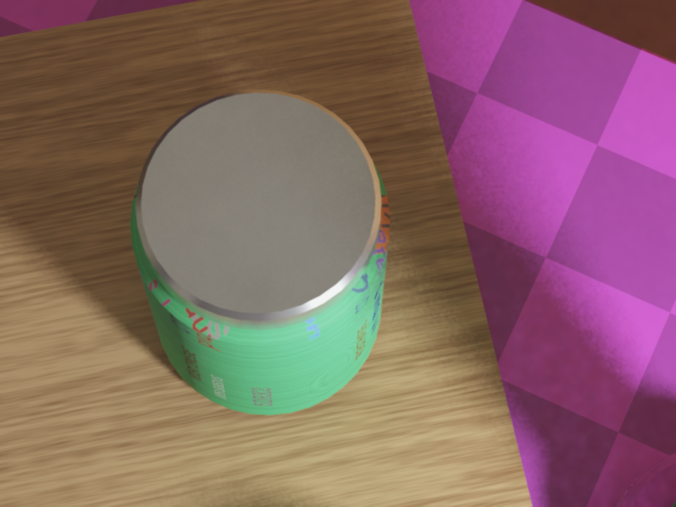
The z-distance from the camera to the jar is 0.607 m.
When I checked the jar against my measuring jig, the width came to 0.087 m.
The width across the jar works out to 0.087 m.
